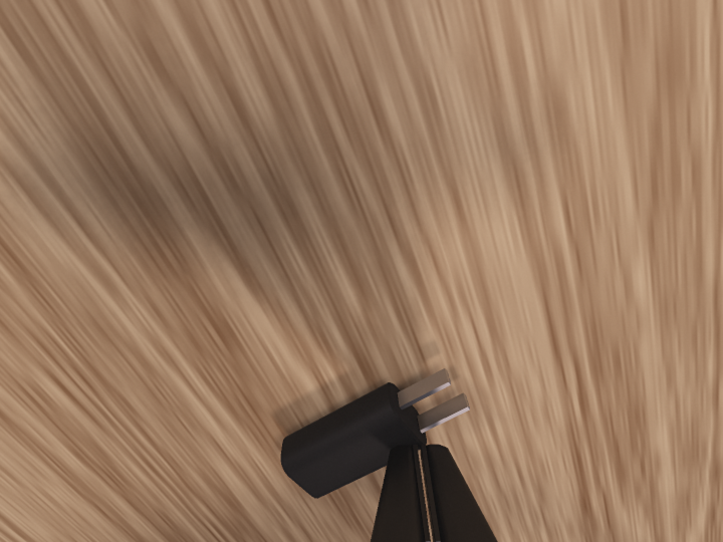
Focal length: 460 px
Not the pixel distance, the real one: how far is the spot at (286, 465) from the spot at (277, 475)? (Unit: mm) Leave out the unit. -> 28
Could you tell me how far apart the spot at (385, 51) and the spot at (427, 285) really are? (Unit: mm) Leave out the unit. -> 64
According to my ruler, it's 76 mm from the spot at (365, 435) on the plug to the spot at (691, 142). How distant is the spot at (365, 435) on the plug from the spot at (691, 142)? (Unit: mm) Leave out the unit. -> 76
